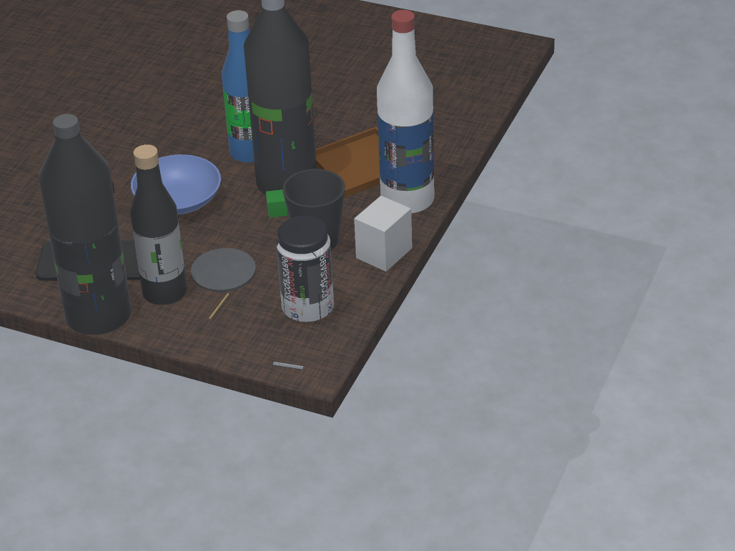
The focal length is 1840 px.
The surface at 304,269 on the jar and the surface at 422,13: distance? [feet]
Just about 2.5 ft.

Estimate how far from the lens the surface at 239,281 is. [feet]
It's 8.1 ft away.

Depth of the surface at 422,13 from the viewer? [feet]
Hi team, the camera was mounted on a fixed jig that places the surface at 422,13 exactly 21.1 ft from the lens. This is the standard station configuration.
The answer is 21.1 ft.

